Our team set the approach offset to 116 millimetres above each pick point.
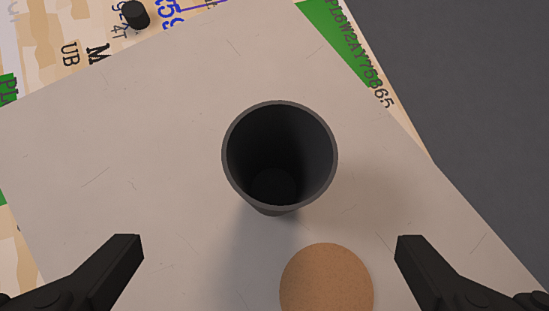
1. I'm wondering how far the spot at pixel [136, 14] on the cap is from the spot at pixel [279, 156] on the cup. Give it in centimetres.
22.8 cm
